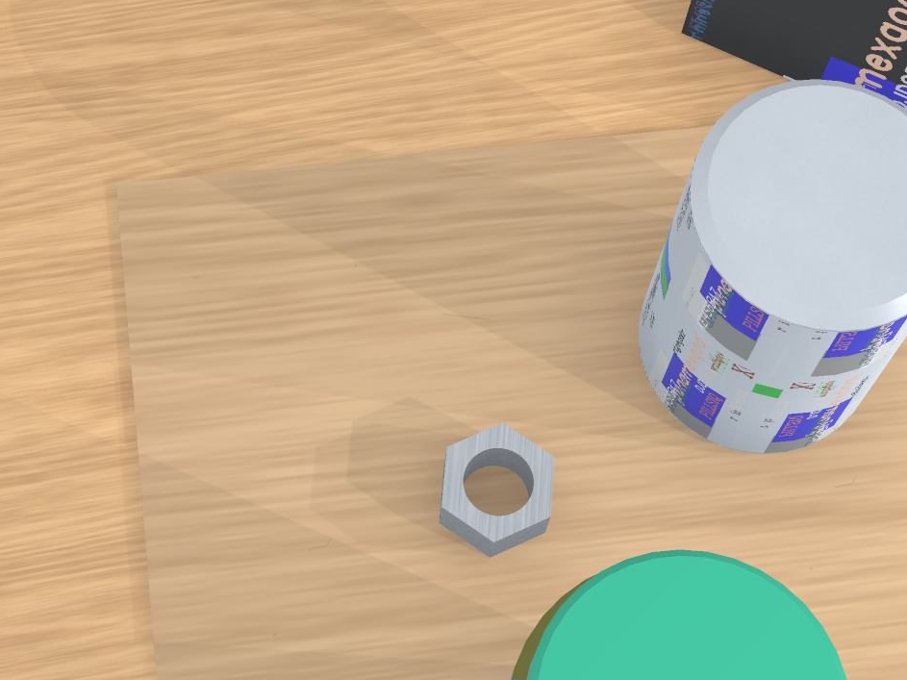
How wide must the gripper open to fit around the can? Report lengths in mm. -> 72
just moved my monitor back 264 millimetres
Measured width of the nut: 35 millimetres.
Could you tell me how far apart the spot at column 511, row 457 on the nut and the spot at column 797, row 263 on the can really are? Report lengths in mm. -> 133
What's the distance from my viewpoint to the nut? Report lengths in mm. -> 673
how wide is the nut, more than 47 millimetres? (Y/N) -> N.
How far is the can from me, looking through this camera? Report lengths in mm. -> 588
